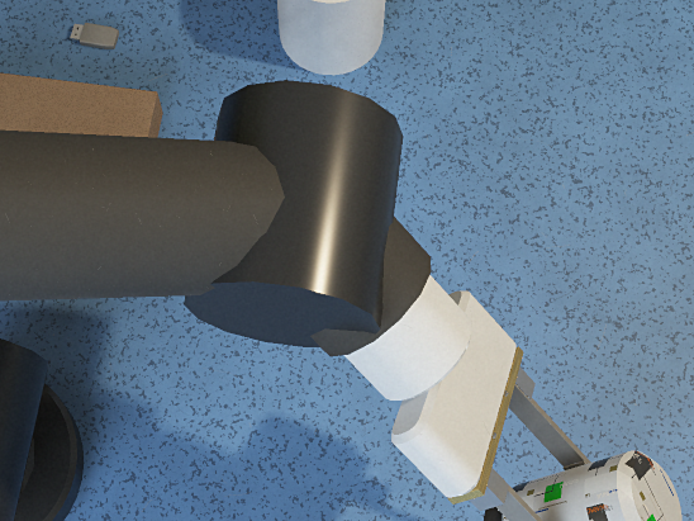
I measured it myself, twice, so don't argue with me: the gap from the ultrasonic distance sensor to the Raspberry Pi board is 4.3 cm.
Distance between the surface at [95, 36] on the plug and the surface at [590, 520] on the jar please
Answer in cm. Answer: ~57.2 cm
